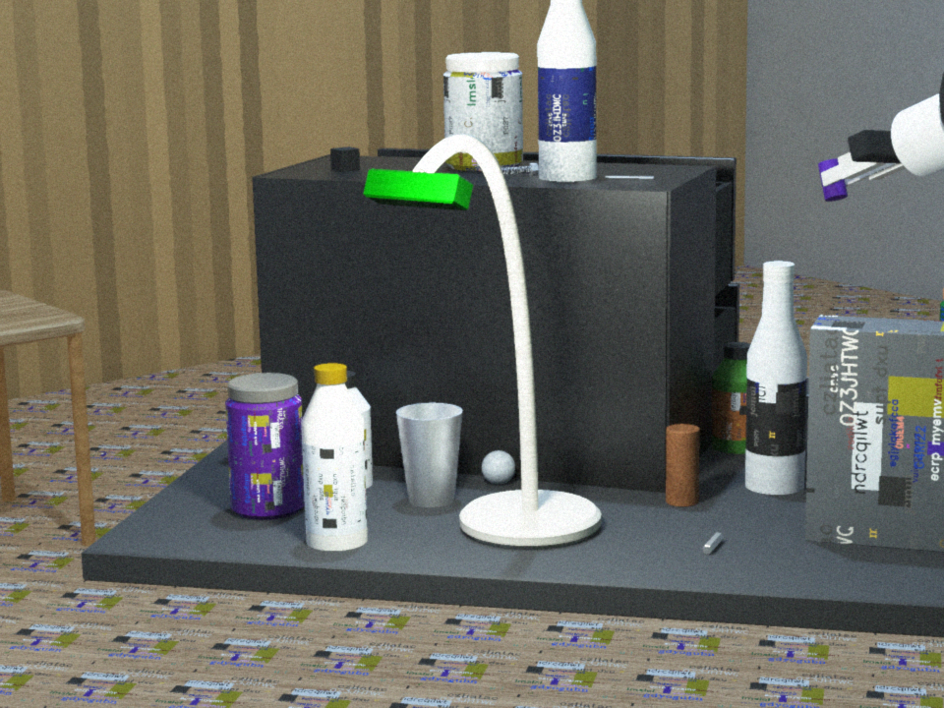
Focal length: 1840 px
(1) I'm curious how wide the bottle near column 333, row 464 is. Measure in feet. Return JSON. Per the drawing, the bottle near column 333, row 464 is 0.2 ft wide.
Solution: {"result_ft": 0.2}
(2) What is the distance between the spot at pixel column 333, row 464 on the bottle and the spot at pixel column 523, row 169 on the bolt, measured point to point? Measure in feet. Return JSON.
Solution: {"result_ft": 1.5}
